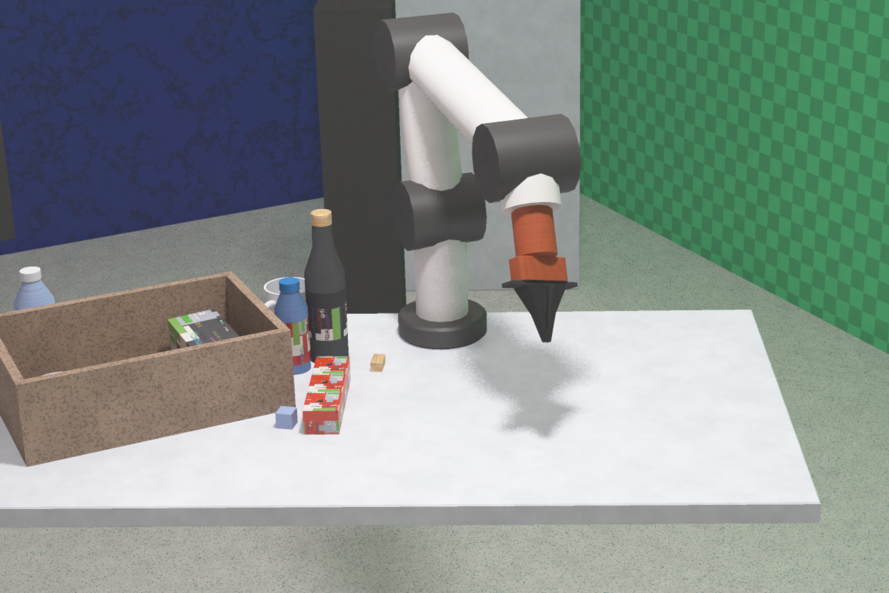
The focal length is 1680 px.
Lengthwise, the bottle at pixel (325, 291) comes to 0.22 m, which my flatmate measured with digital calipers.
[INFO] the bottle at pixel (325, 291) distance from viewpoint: 2.42 m.
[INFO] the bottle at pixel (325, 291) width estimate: 0.06 m.
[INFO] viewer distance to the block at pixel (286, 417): 2.26 m.
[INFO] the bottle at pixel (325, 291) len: 0.22 m.
